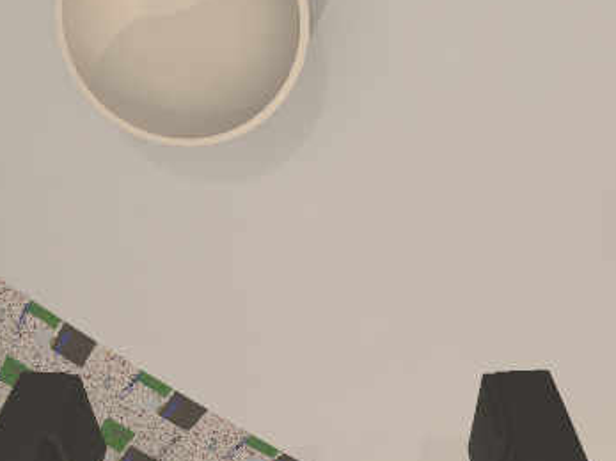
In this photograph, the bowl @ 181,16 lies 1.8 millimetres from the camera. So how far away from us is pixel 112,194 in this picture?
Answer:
298 millimetres
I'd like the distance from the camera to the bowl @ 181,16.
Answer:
Roughly 245 millimetres. The 1.8 millimetres figure must have the wrong number or unit.
